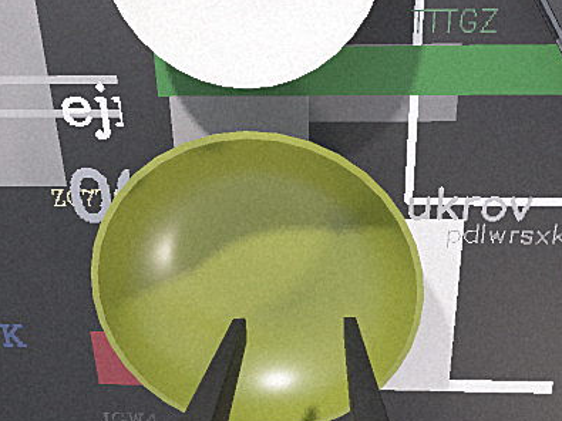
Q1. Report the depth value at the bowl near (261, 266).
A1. 23.1 centimetres

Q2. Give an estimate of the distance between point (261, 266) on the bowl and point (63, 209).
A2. 10.7 centimetres

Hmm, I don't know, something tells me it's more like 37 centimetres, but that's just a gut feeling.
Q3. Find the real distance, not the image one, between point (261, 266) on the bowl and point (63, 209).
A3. 10.7 centimetres

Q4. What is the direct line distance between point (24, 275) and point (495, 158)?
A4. 25.6 centimetres

